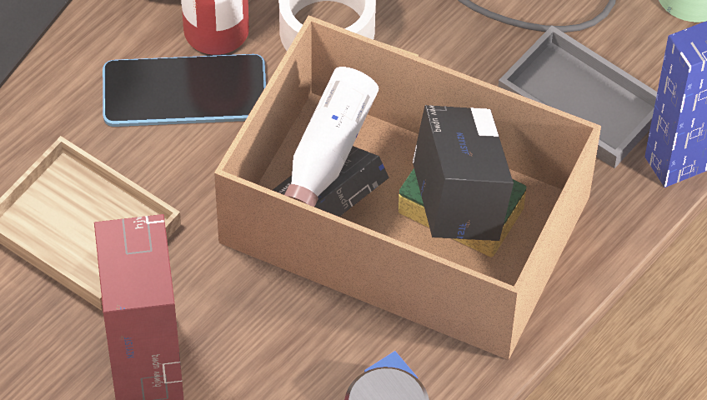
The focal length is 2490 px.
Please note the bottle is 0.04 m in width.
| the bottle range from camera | 2.09 m |
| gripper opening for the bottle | 0.04 m |
